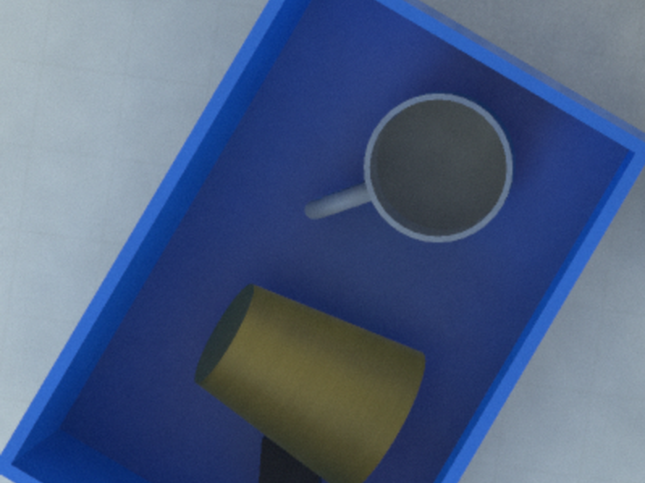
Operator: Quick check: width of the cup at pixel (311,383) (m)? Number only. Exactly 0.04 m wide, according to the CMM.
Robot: 0.04
